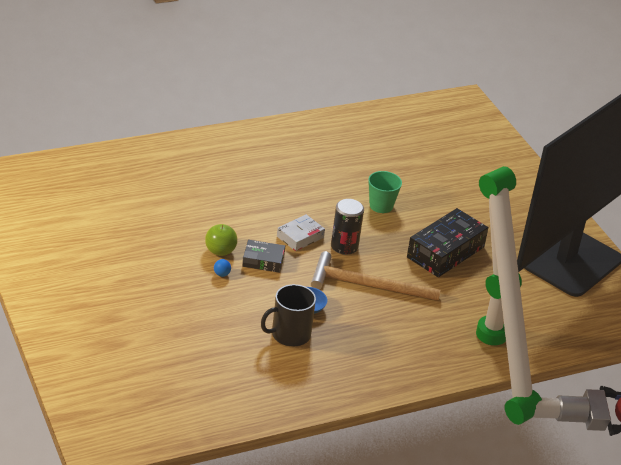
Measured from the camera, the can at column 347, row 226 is 3.5 metres away.
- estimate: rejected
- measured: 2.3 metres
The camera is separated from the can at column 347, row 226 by 2.3 metres.
